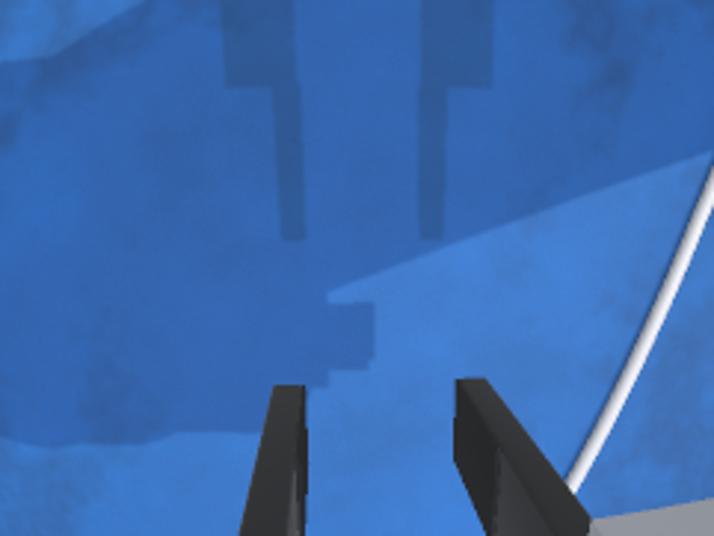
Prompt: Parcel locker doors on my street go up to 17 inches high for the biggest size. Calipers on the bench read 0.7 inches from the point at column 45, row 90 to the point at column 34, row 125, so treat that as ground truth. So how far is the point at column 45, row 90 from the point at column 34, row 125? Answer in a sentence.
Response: Between the point at column 45, row 90 and the point at column 34, row 125, the distance is 0.7 inches.

